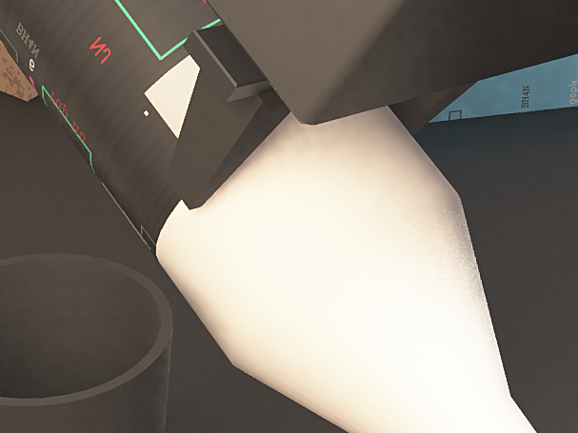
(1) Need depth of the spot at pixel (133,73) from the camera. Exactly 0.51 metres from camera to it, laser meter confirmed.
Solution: 0.51 metres
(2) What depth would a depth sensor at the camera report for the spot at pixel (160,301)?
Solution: ~0.493 metres
